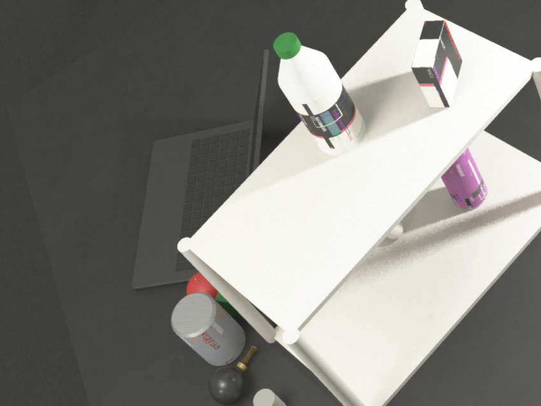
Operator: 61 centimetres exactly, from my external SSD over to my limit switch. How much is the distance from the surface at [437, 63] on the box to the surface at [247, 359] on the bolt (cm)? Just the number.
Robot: 56
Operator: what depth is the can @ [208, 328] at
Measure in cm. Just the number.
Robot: 153
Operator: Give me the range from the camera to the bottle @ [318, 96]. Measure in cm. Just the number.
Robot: 127
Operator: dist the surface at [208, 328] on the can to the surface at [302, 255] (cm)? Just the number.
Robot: 29
